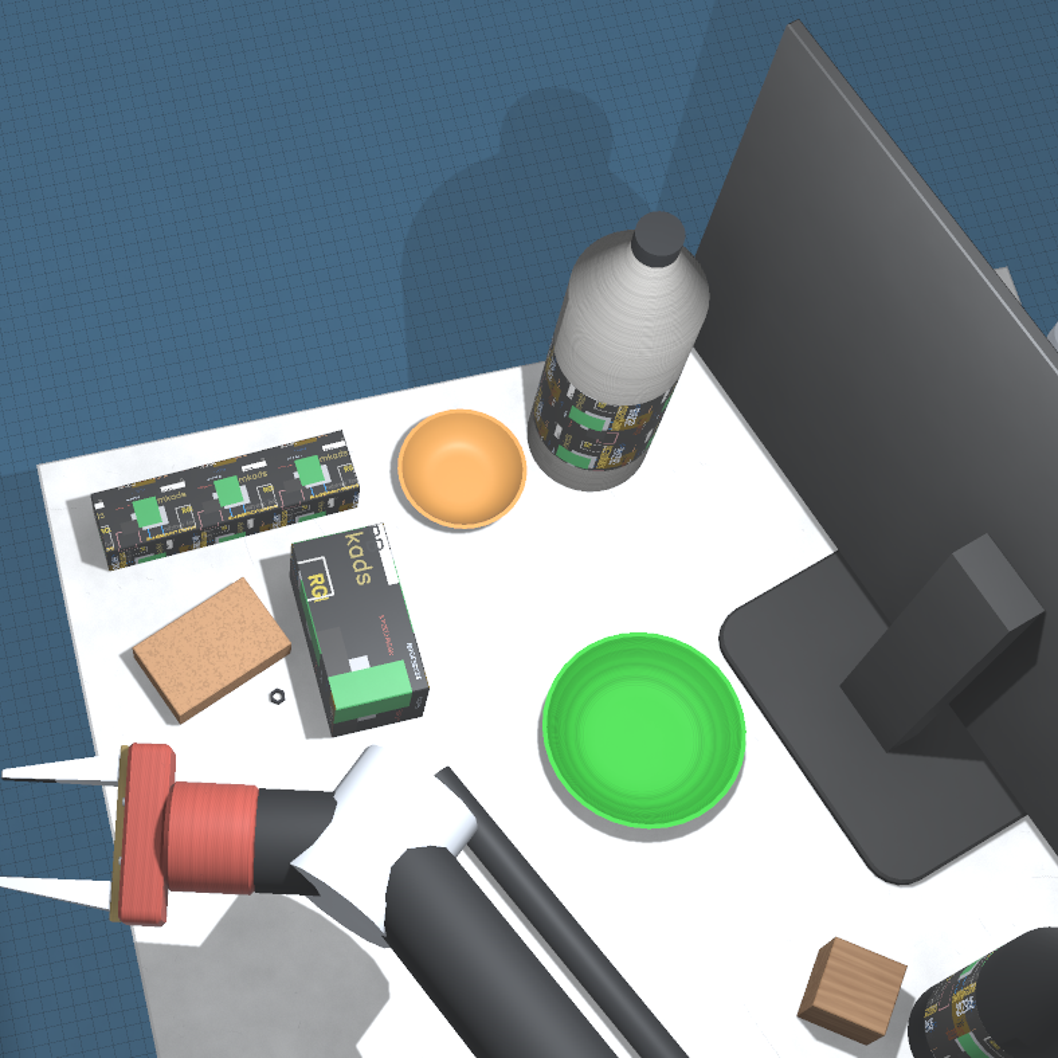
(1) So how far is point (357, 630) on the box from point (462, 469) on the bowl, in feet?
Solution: 0.6ft.
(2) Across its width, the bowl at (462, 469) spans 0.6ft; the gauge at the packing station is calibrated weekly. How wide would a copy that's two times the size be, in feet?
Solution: 1.2ft.
